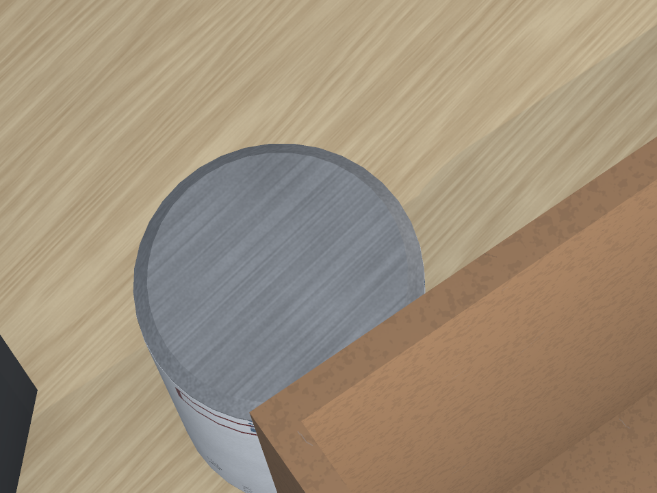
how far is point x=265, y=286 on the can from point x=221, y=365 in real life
0.023 m
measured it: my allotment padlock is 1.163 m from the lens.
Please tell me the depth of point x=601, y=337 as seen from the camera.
0.584 m
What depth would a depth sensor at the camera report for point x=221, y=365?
0.591 m
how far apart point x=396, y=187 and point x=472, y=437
0.146 m
